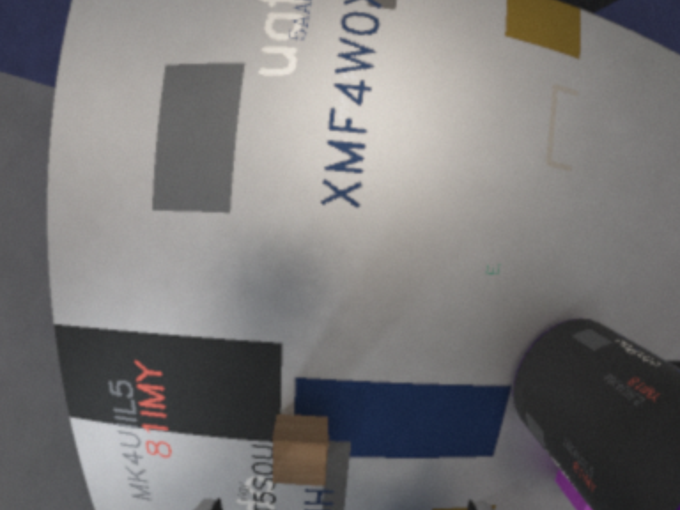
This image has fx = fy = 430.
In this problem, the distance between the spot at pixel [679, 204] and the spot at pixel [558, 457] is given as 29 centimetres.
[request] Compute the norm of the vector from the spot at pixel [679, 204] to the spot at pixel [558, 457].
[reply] 29 centimetres
